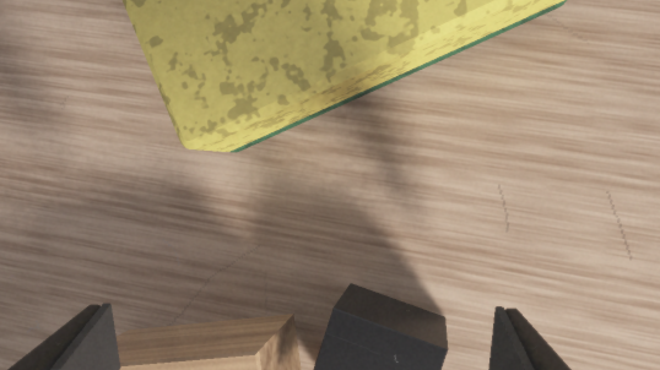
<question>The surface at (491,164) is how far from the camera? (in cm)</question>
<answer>15 centimeters</answer>
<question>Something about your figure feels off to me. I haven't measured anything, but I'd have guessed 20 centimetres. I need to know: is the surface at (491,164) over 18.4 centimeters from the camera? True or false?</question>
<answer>false</answer>
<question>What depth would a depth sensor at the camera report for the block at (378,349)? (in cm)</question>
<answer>12.9 centimeters</answer>
